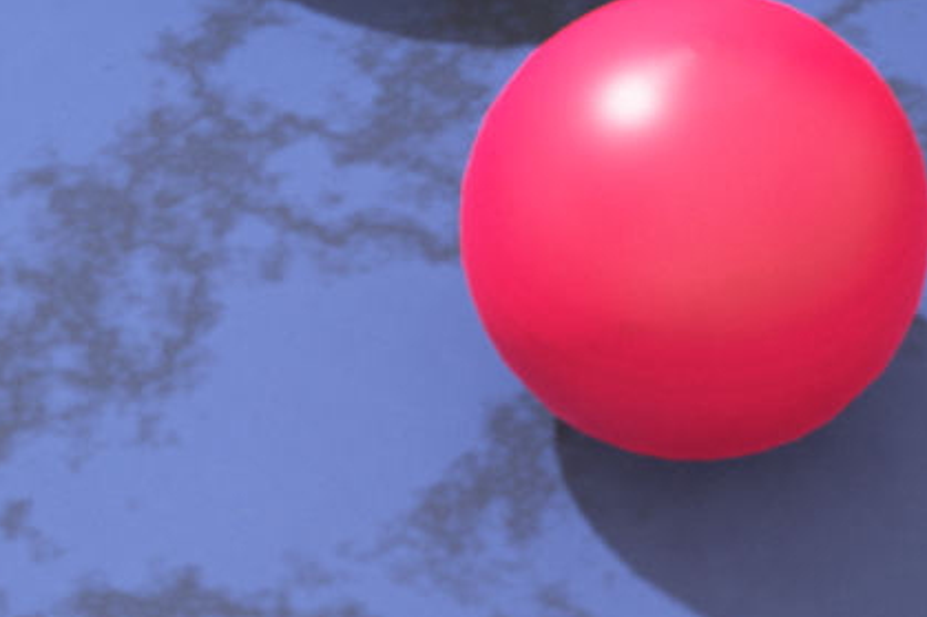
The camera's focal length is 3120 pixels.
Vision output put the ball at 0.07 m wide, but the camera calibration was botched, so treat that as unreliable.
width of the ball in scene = 0.06 m
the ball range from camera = 0.41 m
